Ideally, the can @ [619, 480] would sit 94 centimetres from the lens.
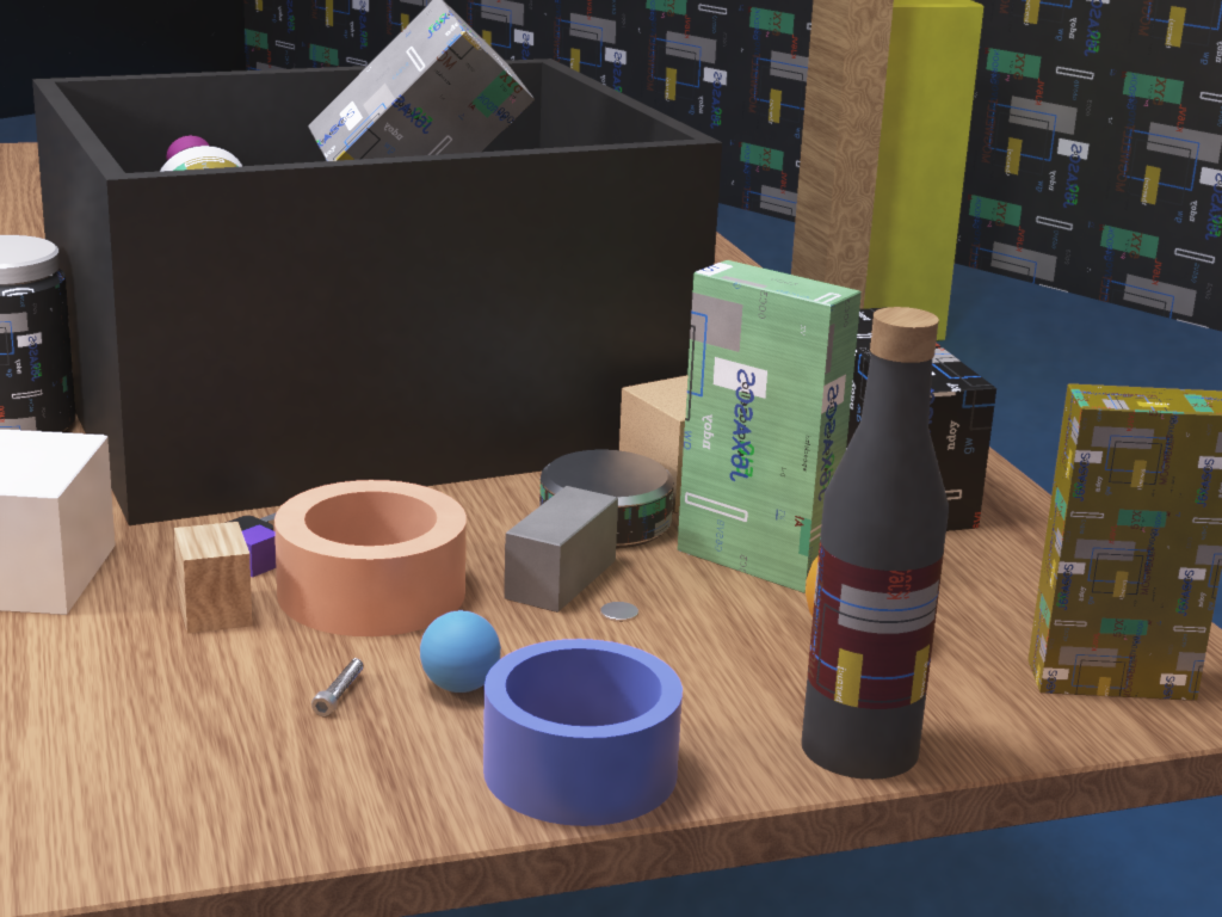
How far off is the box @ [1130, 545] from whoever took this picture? Maybe 97.2 centimetres.
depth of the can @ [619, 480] Its depth is about 116.5 centimetres.
